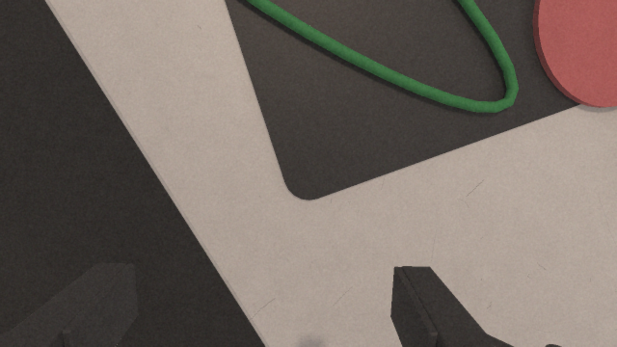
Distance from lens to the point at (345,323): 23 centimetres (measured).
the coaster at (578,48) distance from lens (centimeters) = 24.9
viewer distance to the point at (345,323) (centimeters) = 23
